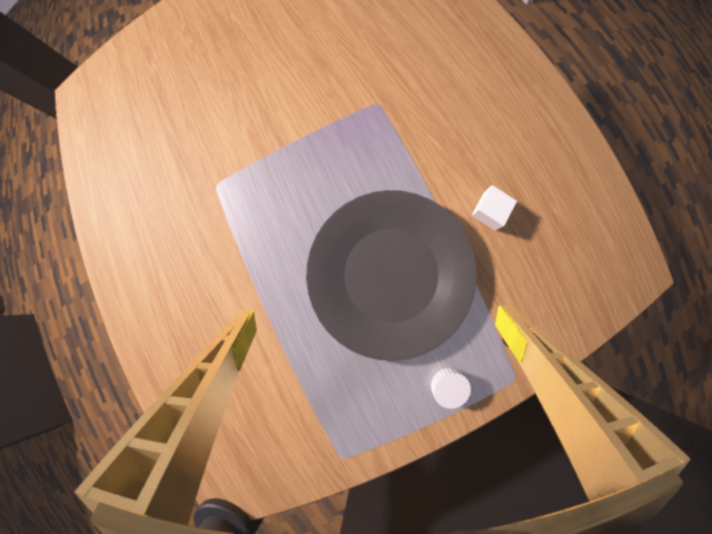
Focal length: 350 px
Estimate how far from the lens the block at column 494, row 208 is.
About 35.6cm.
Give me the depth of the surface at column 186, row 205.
It's roughly 42.1cm from the lens.
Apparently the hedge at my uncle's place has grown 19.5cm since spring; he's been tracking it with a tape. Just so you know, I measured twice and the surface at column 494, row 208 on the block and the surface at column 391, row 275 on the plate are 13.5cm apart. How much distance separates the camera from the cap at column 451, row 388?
35.3cm from the camera.
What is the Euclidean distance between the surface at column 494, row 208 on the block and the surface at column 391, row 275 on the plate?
13.5cm
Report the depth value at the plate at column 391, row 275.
Depth: 38.8cm.
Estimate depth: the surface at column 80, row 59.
147.8cm.
